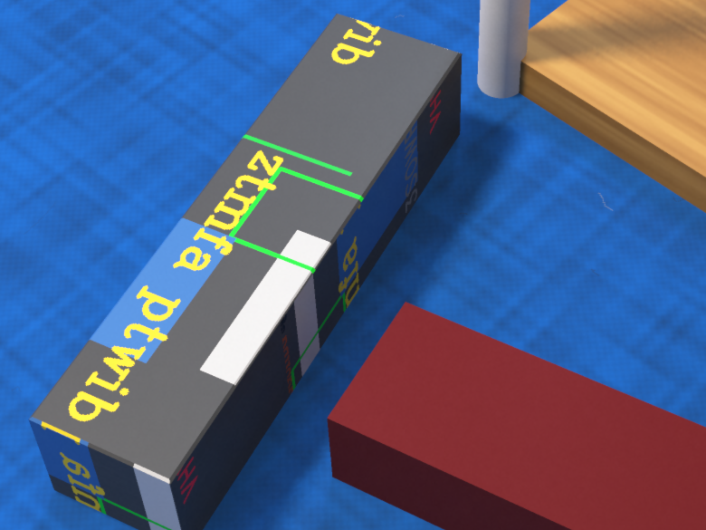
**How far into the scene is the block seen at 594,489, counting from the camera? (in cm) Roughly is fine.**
40 centimeters

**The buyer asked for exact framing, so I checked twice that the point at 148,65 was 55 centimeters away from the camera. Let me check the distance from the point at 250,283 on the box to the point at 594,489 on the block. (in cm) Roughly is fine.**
11 centimeters

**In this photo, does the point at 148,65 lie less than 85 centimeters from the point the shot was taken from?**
Yes

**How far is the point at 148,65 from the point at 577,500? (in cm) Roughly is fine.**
24 centimeters

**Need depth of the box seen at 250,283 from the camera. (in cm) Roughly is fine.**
44 centimeters

